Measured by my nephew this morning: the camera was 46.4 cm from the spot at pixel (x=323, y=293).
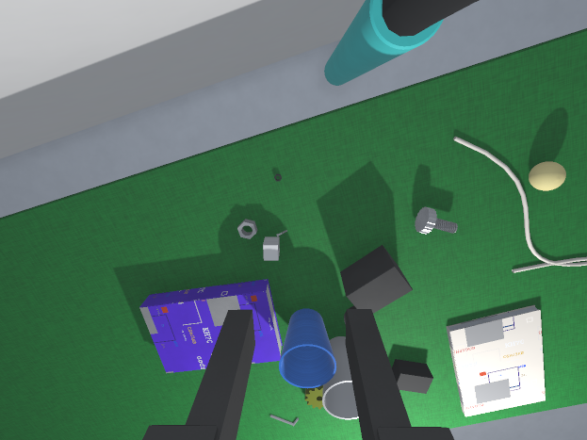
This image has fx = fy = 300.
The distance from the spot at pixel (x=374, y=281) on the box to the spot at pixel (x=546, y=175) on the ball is 24 cm.
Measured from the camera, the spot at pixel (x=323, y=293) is 46.4 cm away.
